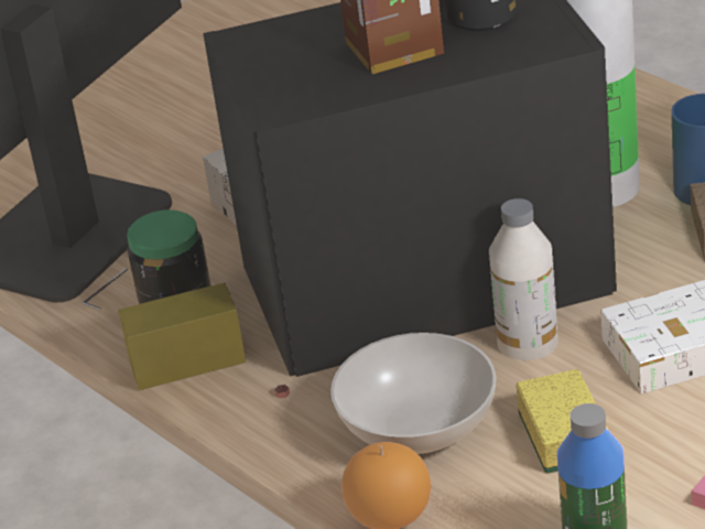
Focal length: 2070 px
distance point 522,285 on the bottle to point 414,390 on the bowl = 0.15 meters.
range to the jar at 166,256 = 2.1 meters.
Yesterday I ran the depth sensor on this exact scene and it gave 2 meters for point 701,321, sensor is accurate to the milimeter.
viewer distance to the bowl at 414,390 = 2.01 meters.
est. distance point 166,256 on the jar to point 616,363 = 0.47 meters.
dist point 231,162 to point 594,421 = 0.54 meters.
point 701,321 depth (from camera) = 2 meters.
